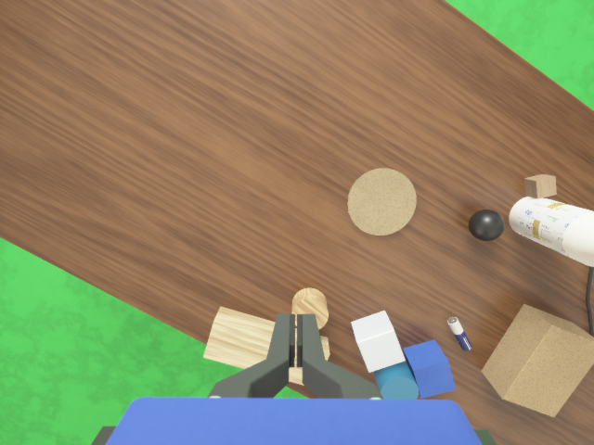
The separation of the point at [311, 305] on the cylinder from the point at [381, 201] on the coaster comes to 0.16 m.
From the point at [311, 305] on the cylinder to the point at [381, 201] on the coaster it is 0.16 m.
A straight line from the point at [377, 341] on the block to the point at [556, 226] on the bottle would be 0.236 m long.
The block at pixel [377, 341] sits 0.428 m from the camera.
